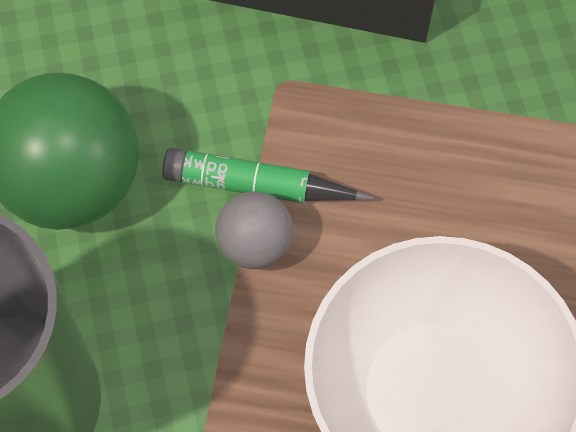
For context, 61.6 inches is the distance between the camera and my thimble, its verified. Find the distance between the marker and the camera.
Around 22.4 inches.
